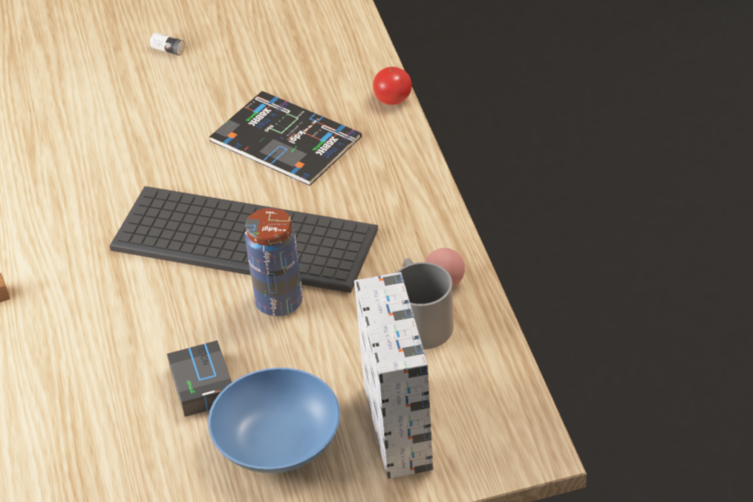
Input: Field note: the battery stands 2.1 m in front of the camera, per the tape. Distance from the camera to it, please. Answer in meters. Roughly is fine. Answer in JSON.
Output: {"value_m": 2.1}
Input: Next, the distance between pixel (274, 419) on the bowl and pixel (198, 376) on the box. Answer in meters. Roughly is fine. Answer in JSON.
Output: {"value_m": 0.1}
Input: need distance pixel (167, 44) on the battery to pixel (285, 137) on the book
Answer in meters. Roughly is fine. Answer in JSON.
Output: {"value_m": 0.2}
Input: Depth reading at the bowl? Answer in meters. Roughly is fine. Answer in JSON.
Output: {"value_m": 1.7}
